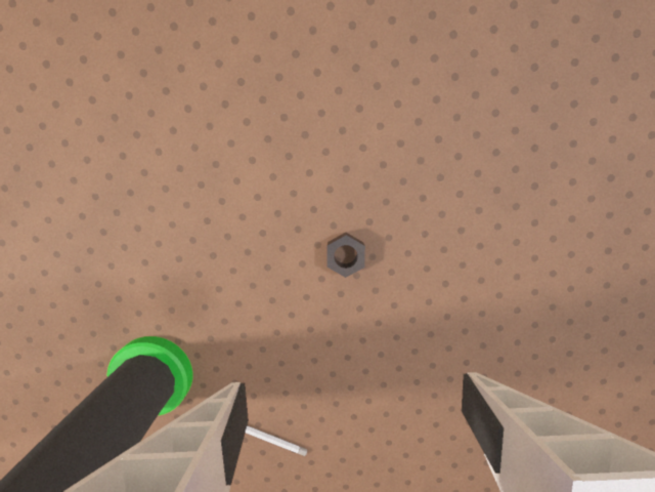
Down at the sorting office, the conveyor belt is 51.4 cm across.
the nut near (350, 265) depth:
39.8 cm
